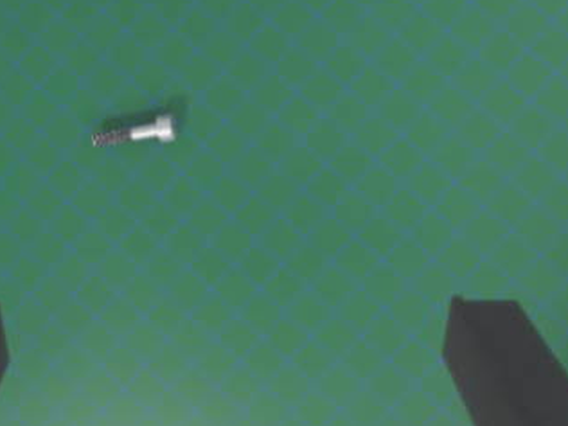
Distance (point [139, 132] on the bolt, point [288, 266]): 56 millimeters
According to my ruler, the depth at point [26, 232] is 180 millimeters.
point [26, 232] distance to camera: 180 millimeters
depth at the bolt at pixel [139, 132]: 170 millimeters
